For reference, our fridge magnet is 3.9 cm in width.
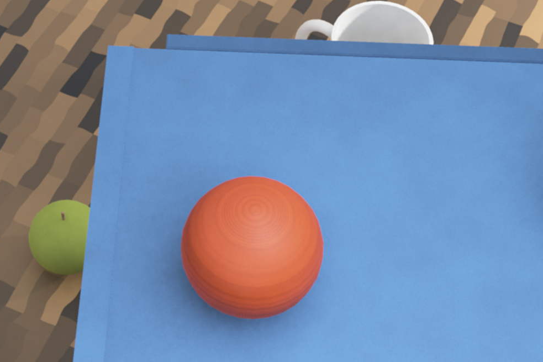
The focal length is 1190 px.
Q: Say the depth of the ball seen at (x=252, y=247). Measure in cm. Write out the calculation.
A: Actual size: about 5.5 cm
Endpoints: (181, 241), (323, 253)
Size in pixels = sqrt((323 - 181)^2 + (253 - 241)^2) = 143 px
Depth = focal length * actual size / size in pixels = 1190 * 5.5 / 143 = 45.8 cm
